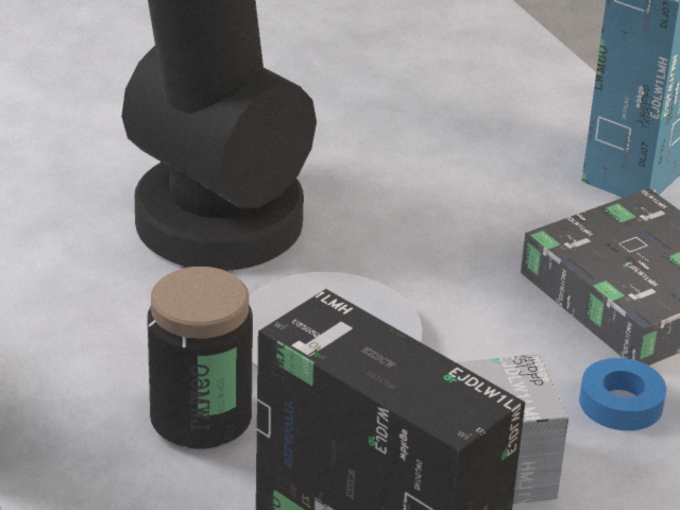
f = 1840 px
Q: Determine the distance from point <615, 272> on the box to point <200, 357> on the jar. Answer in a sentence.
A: As the crow flies, point <615, 272> on the box to point <200, 357> on the jar is 37.1 cm.
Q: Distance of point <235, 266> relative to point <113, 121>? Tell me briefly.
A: From point <113, 121> to point <235, 266> it is 26.4 cm.
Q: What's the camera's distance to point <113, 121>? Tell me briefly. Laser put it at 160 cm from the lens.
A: The distance between the lens and point <113, 121> is 160 cm.
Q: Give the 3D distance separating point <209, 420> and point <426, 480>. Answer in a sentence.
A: The vector from point <209, 420> to point <426, 480> has a length of 27.3 cm.
